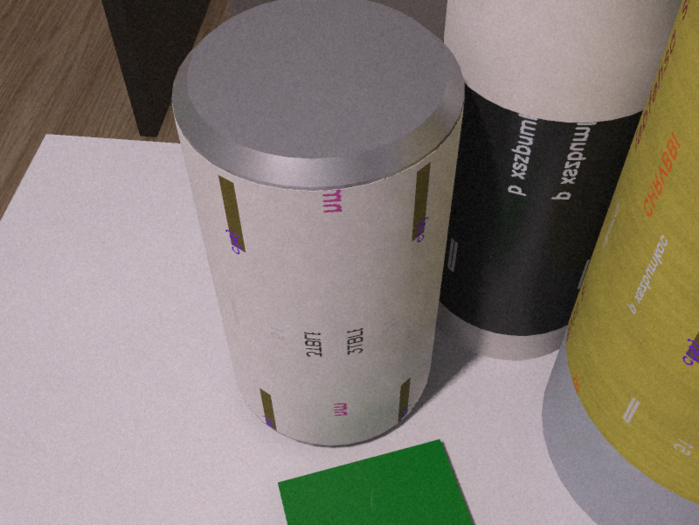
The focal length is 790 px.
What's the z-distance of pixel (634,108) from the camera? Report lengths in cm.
18.9 centimetres

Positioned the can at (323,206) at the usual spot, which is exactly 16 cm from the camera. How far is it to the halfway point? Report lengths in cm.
8 centimetres

